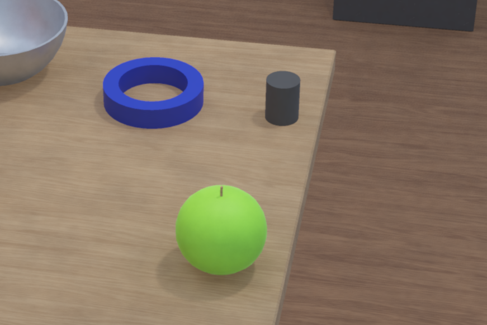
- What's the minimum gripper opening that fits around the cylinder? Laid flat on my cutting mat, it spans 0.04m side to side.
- 0.04m
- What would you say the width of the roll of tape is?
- 0.12m
